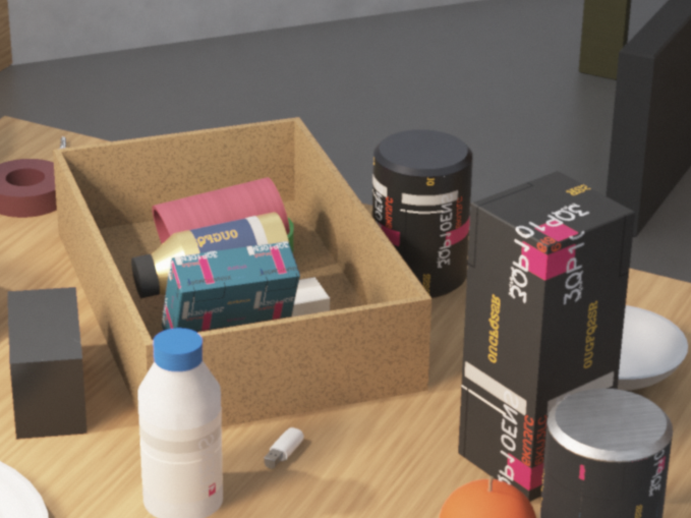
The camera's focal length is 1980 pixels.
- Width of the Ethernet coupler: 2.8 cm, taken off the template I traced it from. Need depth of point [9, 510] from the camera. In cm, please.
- 125 cm
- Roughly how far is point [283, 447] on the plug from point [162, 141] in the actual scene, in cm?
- 35 cm
